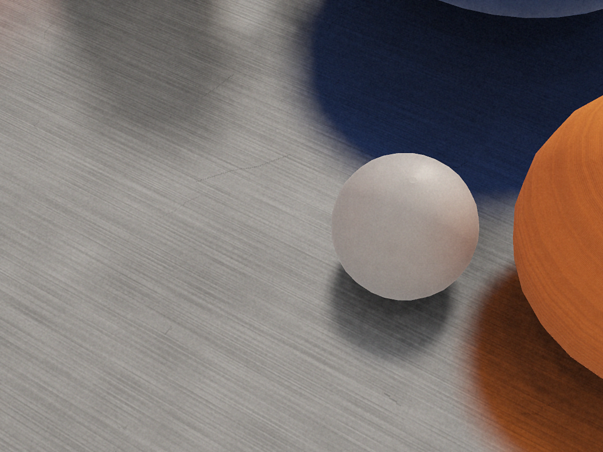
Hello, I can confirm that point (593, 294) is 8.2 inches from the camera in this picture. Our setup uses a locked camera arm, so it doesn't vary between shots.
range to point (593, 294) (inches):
8.2
